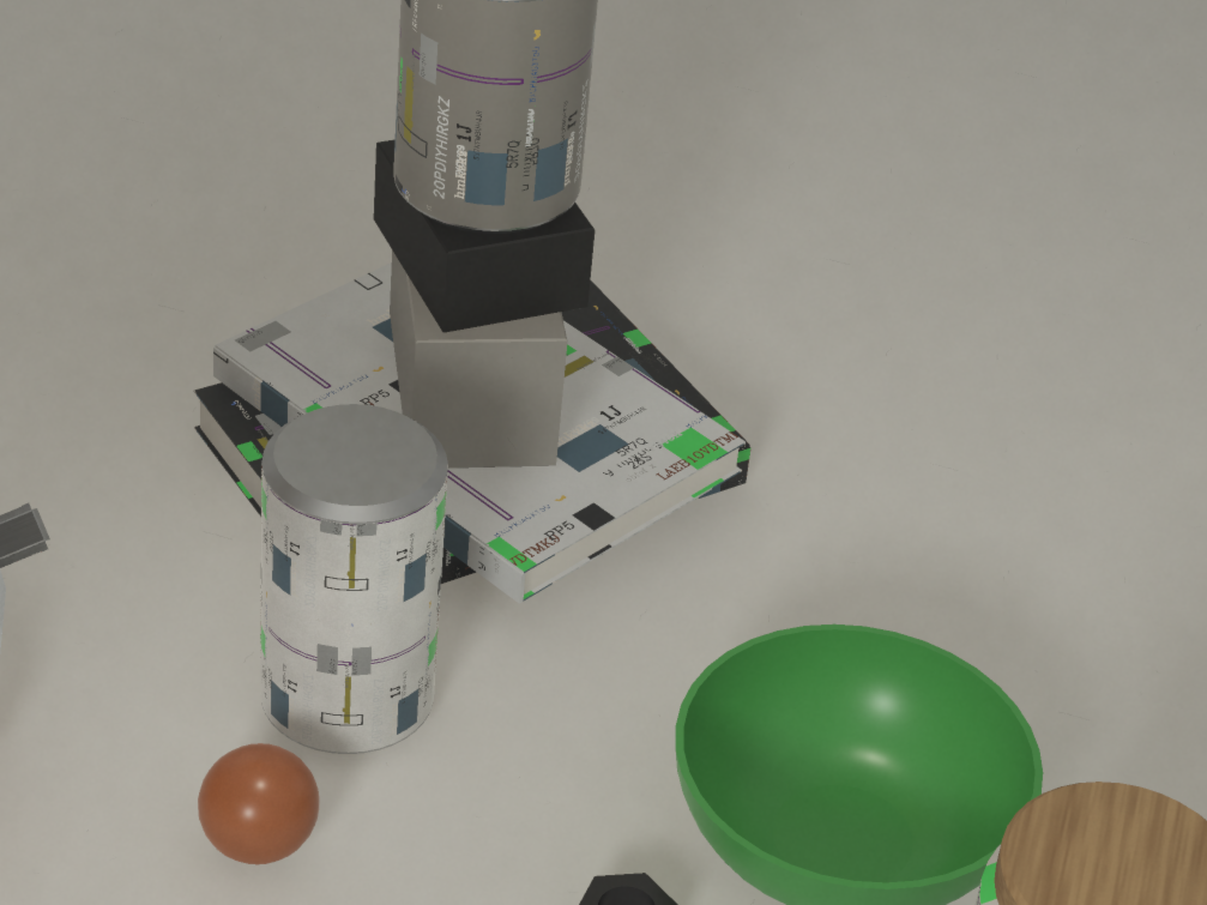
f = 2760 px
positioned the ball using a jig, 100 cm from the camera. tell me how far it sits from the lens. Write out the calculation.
Depth ≈ 100.0 cm, as given
There's nothing to calculate: the depth is 100.0 cm.
